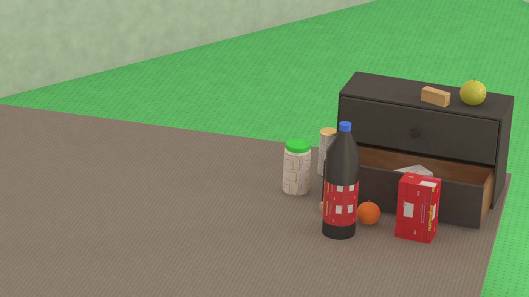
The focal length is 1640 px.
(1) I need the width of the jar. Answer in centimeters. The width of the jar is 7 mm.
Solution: I think there's been a mix-up: it looks like 7 centimetres, not 7 mm.
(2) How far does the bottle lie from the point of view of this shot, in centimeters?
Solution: 419 centimetres
